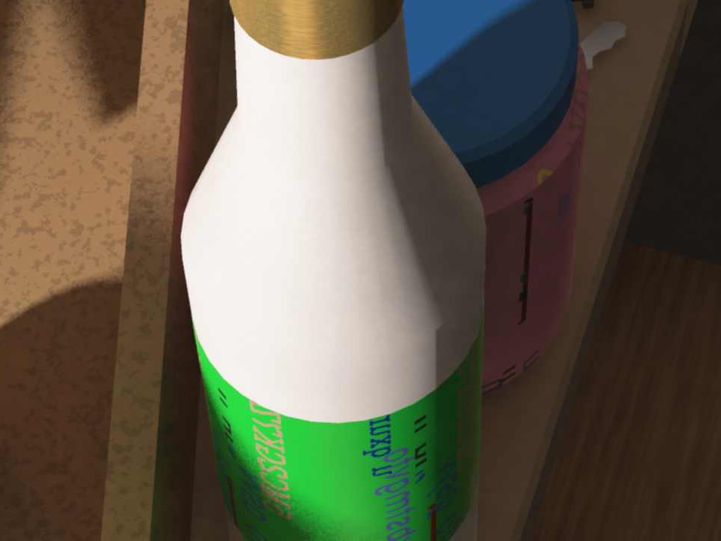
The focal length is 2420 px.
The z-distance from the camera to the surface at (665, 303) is 63.4 inches.
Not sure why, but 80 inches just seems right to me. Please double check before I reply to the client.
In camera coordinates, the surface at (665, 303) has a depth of 63.4 inches.
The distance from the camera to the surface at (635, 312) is 63.3 inches.
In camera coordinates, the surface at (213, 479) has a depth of 23.7 inches.
